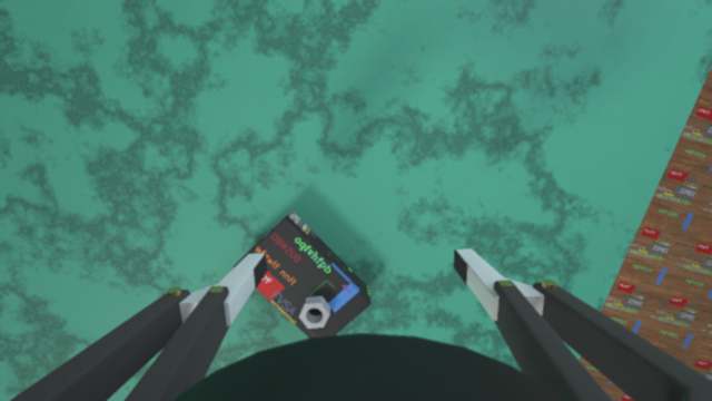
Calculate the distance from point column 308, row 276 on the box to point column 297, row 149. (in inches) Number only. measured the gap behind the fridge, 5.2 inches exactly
3.2
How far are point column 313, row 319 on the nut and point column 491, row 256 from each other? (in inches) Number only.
5
